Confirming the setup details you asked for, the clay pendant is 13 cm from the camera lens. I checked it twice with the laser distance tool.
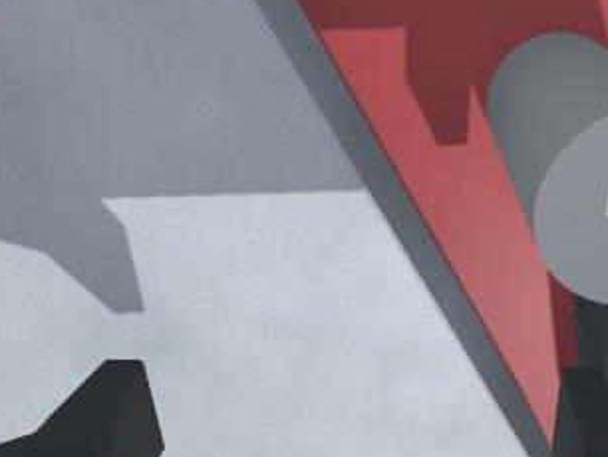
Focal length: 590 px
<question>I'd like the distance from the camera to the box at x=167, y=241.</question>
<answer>In camera coordinates, the box at x=167, y=241 has a depth of 13.8 cm.</answer>
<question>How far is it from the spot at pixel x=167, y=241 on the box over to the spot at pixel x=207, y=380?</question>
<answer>The segment joining the spot at pixel x=167, y=241 on the box and the spot at pixel x=207, y=380 has a length of 4 cm.</answer>
